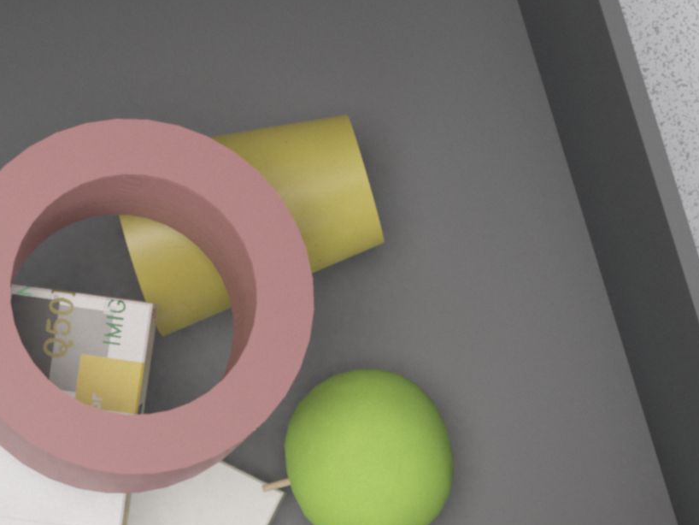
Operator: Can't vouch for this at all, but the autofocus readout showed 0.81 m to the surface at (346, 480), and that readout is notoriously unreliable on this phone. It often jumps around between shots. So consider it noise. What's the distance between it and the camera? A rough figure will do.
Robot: Approximately 0.64 m.
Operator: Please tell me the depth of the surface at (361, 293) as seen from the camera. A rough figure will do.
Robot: Approximately 0.71 m.
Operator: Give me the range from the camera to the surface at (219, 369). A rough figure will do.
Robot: Approximately 0.71 m.
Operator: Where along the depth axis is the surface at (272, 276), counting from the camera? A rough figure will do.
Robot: Approximately 0.59 m.
